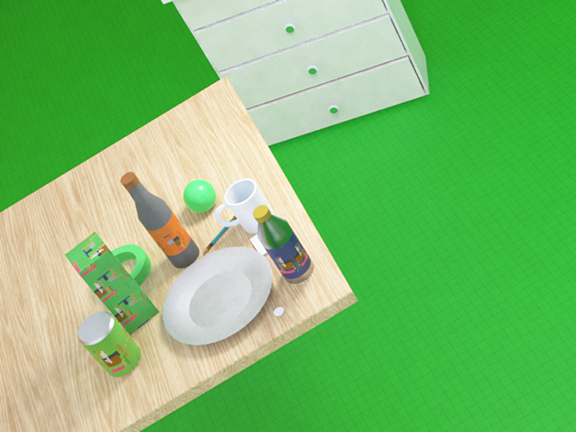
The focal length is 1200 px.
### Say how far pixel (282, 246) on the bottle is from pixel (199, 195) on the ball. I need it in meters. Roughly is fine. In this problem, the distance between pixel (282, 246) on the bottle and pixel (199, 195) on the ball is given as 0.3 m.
Using the given value, 0.3 m.

